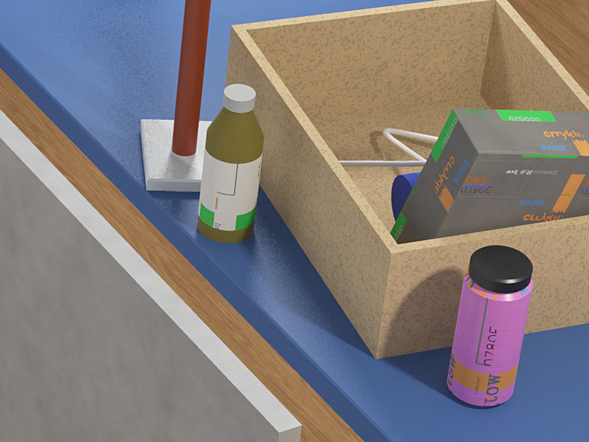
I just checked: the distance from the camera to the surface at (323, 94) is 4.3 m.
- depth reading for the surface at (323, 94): 4.3 m
